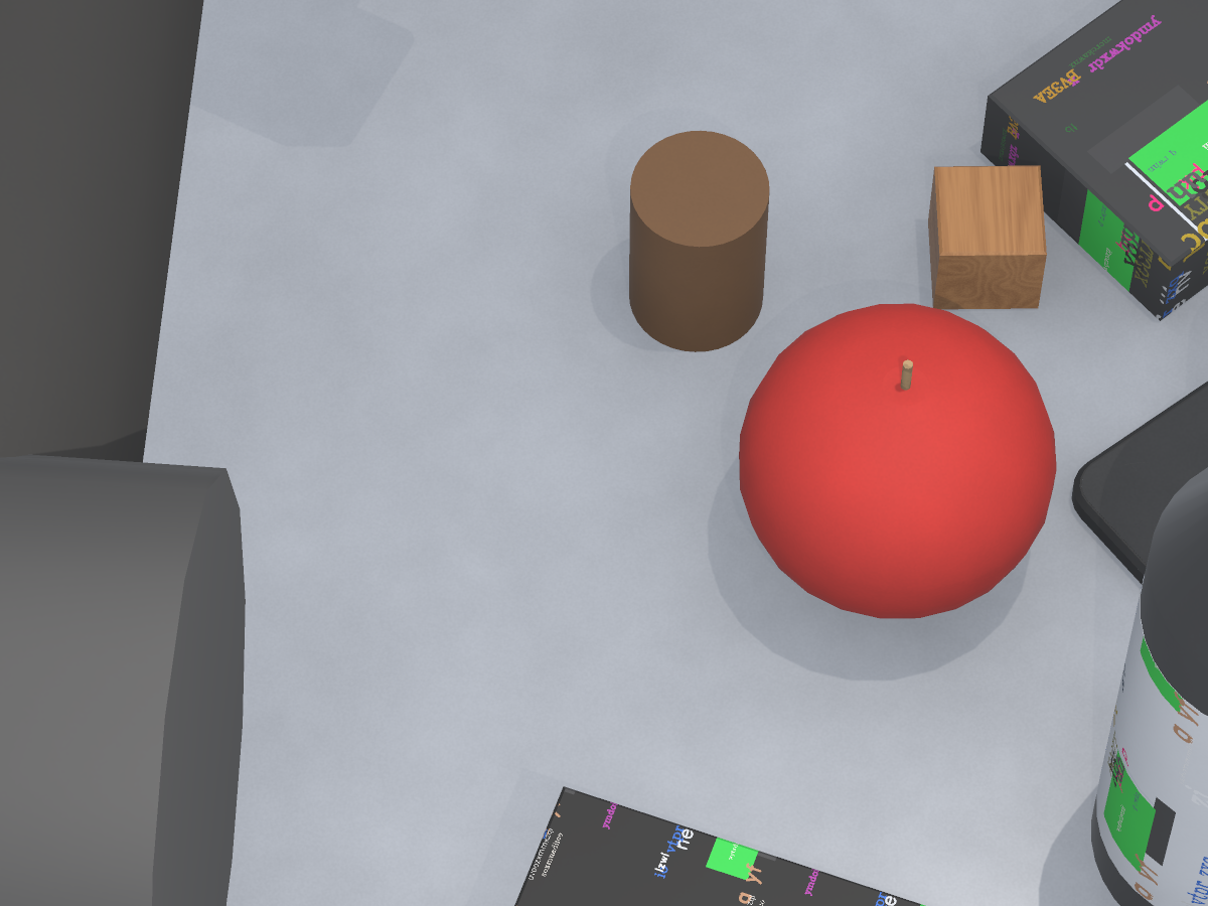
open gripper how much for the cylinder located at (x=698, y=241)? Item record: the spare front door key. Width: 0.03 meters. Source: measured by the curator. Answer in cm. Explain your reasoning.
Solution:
Distance ≈ 118.1 cm
Opposite edges: (629, 240), (765, 242)
Apparent span = sqrt((765 - 629)^2 + (242 - 240)^2) = 136 px
Focal length ≈ 4520 px
True span = distance * apparent span / focal length = 118.1 * 136 / 4520 = 3.6 cm
